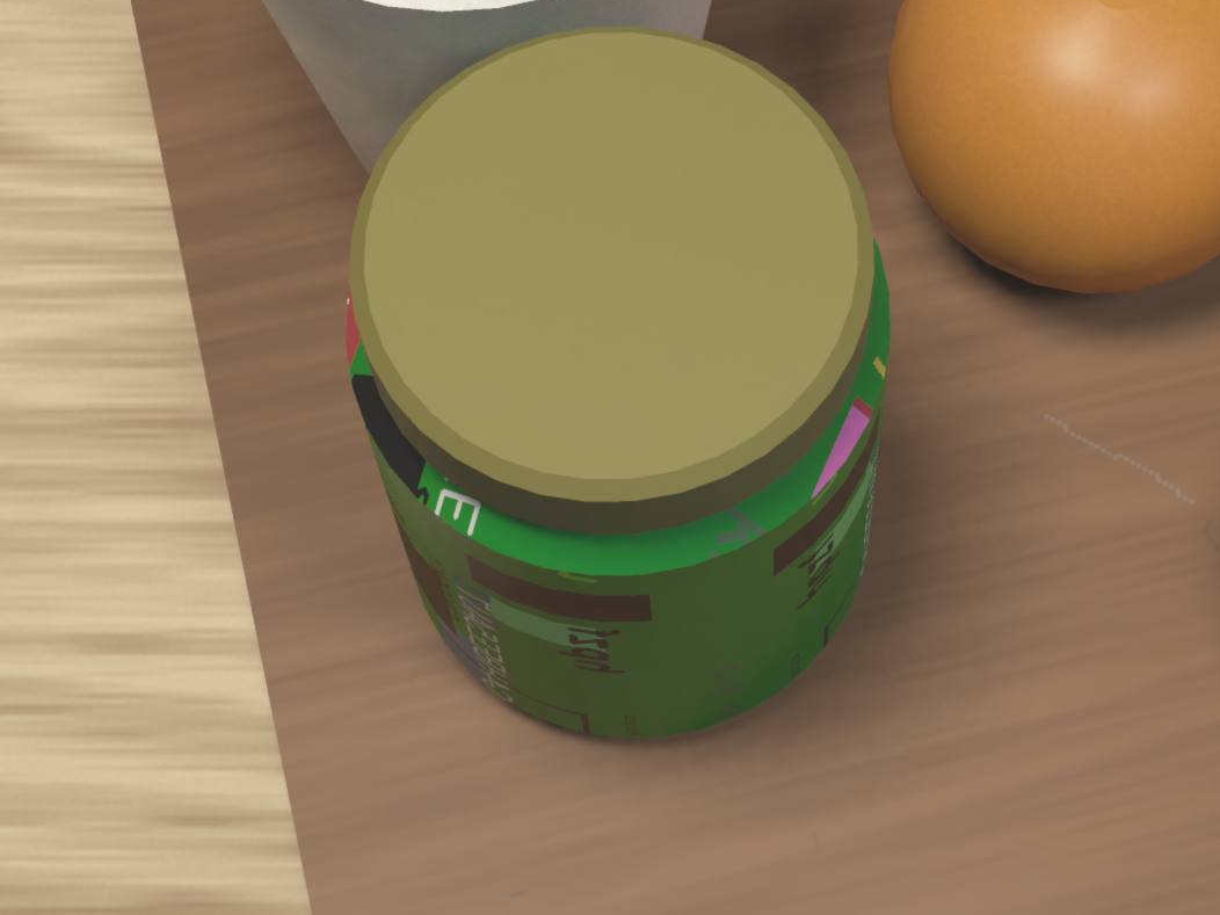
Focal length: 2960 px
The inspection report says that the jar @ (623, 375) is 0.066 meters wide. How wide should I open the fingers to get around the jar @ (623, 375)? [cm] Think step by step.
Real size ≈ 6.6 cm, as given
So the width is 6.6 cm.
